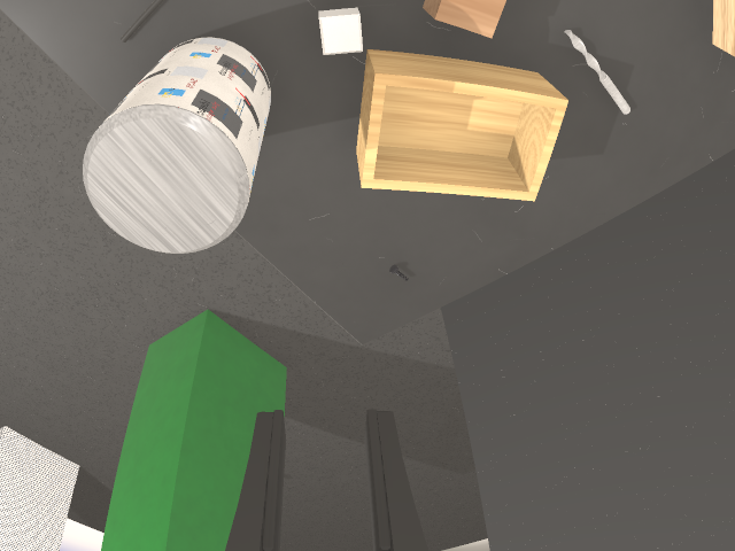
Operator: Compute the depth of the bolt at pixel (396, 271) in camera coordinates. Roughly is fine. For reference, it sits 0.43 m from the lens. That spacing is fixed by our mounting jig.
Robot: 0.43 m.
